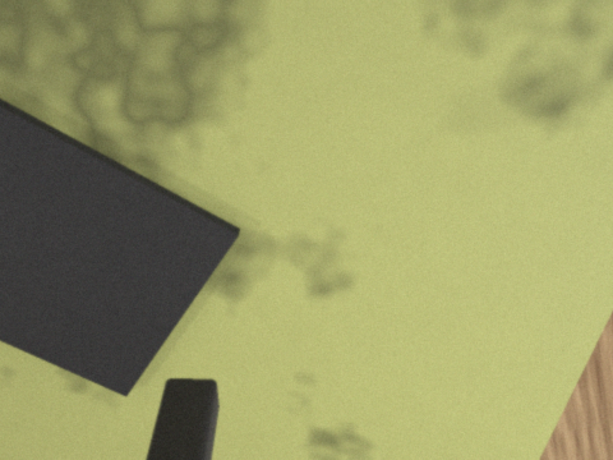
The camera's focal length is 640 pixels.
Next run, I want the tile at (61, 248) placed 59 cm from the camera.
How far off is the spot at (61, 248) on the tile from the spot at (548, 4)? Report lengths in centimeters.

14

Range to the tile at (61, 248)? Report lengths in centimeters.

18

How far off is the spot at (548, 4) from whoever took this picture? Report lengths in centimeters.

14.8

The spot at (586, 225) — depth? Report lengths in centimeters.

17.8

